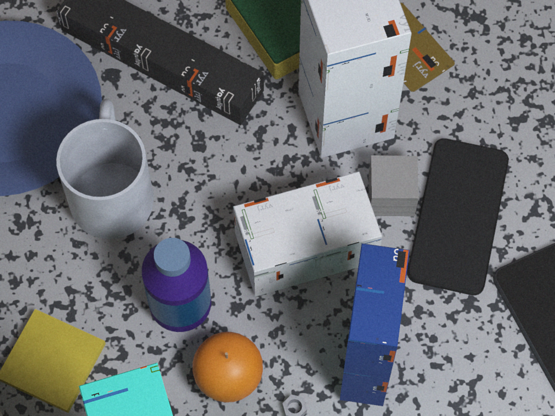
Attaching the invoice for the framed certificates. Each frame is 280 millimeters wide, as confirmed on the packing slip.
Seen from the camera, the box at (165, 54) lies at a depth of 1431 millimeters.
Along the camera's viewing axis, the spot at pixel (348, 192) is 1347 millimeters out.
